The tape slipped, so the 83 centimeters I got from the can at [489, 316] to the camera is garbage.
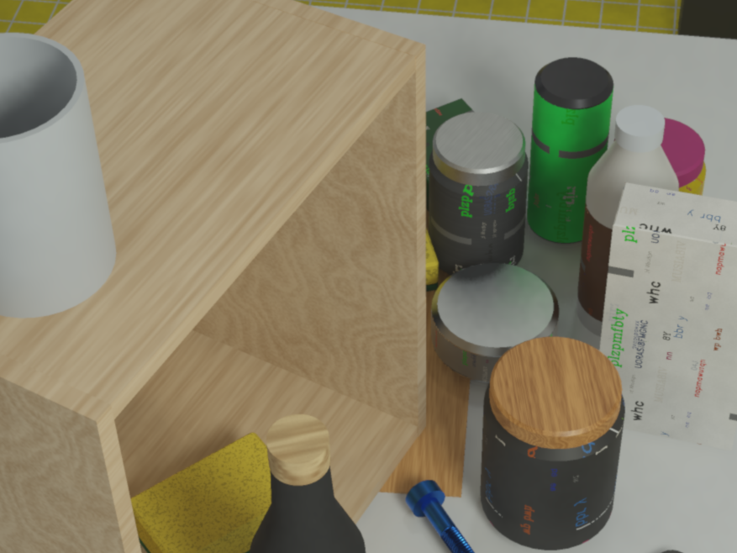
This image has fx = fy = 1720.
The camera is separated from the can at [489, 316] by 113 centimeters.
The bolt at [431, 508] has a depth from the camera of 105 centimeters.
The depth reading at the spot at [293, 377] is 113 centimeters.
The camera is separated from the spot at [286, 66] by 88 centimeters.
